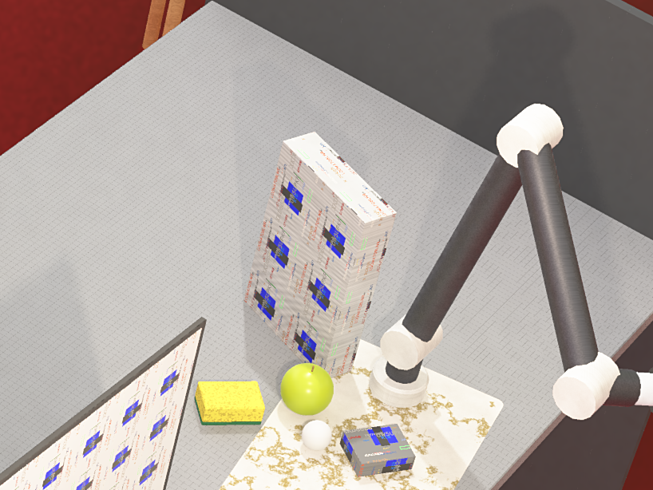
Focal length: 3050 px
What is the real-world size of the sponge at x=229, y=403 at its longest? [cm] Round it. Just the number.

10

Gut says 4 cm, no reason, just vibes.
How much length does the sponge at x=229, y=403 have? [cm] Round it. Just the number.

10

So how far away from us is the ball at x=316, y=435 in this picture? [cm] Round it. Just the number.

431

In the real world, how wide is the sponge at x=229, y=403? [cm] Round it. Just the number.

6

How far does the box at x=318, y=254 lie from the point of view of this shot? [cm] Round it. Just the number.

437

